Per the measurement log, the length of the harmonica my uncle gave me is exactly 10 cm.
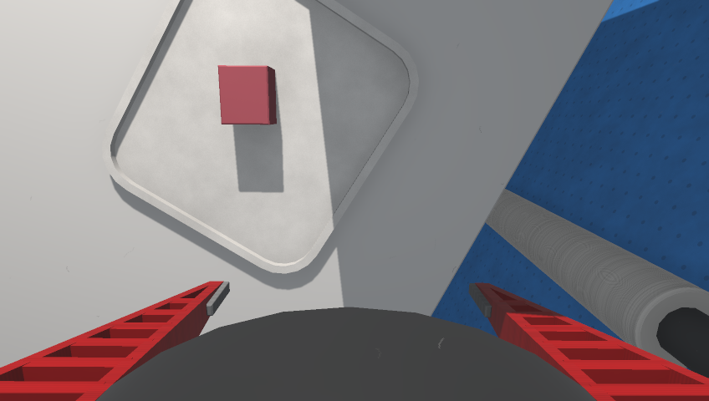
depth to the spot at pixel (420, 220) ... 39.8 cm
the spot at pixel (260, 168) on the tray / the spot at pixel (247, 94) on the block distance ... 7.4 cm
